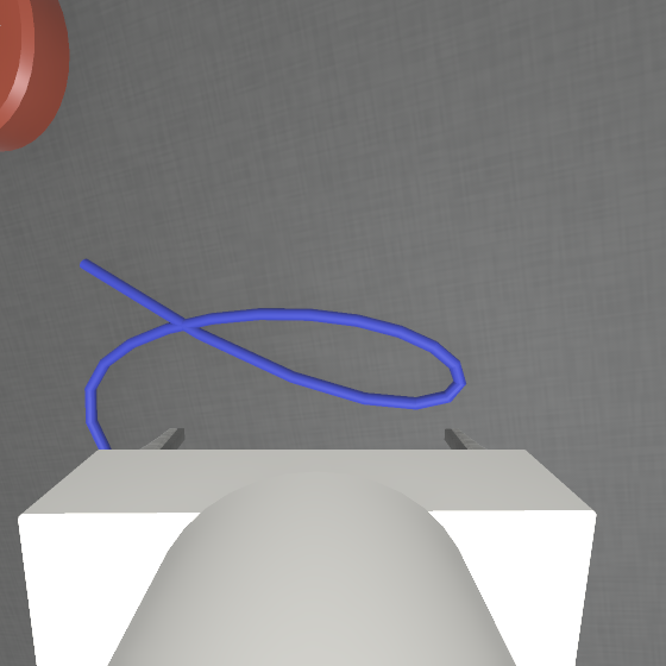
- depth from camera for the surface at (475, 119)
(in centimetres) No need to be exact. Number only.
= 15
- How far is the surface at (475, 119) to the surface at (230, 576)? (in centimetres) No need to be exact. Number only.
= 17
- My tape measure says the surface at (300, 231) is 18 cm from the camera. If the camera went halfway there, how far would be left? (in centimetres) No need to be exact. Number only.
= 9
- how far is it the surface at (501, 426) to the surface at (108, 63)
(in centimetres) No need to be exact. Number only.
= 25
